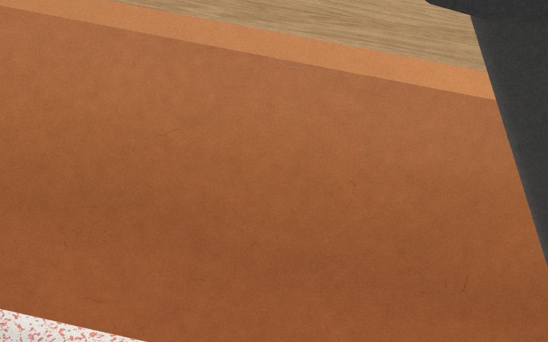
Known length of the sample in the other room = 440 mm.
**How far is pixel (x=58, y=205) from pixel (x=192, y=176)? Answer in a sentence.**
I'd say 91 mm.

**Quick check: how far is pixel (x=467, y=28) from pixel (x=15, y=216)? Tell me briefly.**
Just about 1500 mm.

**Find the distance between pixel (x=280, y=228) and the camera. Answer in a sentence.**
It's 1145 mm away.

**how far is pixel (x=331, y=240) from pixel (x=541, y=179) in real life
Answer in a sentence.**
It comes to 353 mm.

